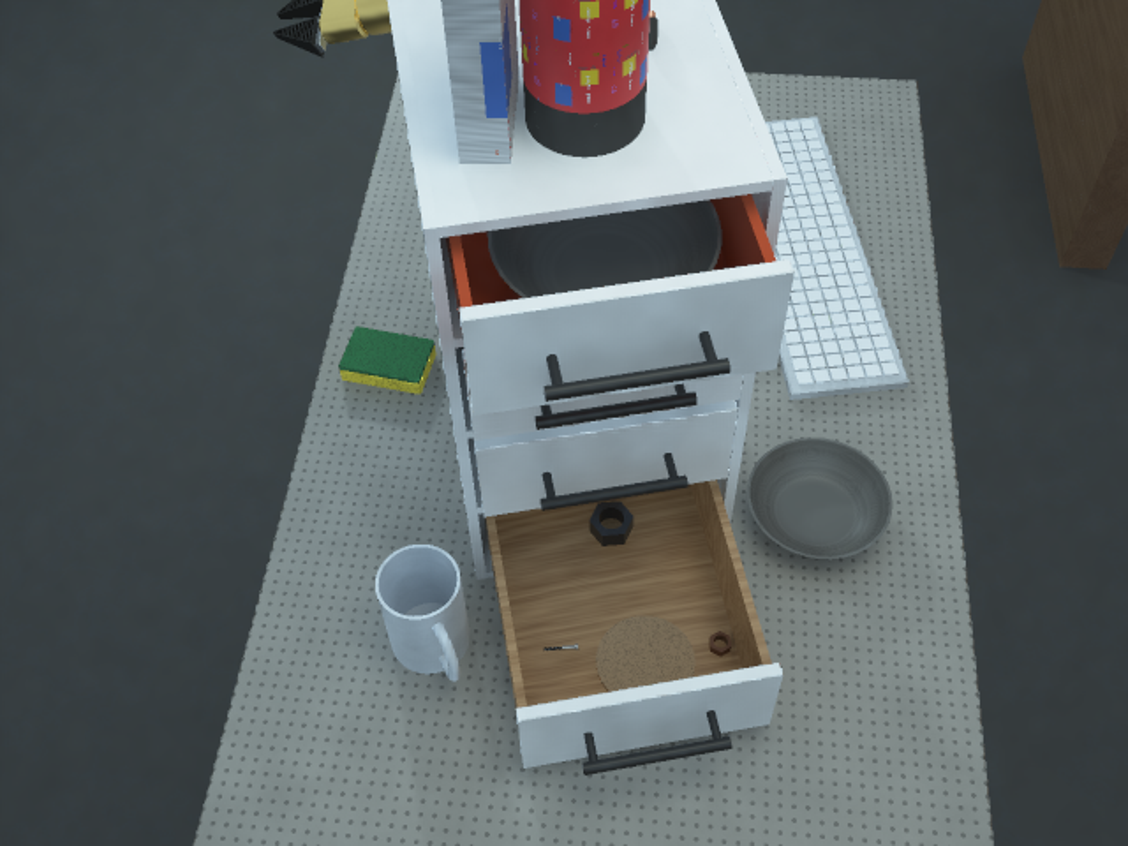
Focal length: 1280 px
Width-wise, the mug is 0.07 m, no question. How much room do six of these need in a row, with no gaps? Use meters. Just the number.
0.42
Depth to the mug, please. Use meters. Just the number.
1.2
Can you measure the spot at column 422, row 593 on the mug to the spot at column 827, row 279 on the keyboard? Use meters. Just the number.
0.58
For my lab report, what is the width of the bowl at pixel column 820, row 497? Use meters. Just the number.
0.14
